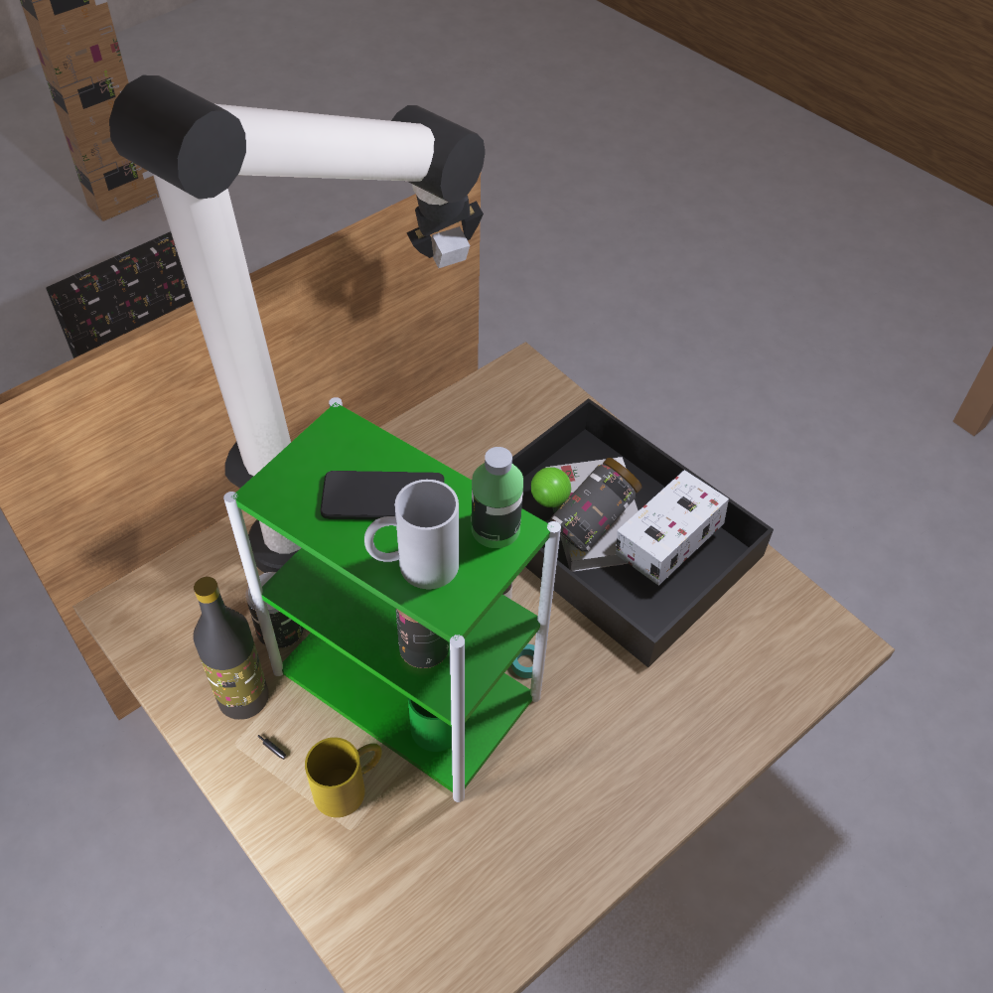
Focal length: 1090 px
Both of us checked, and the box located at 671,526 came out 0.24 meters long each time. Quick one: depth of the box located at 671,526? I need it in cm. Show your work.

Physical size ≈ 24.0 cm (as stated)
Edges: (631, 564), (711, 487)
Apparent size = √((711 − 631)² + (564 − 487)²) = 111 px
Depth = focal length × physical size / apparent size = 1090 × 24.0 / 111 = 235.7 cm
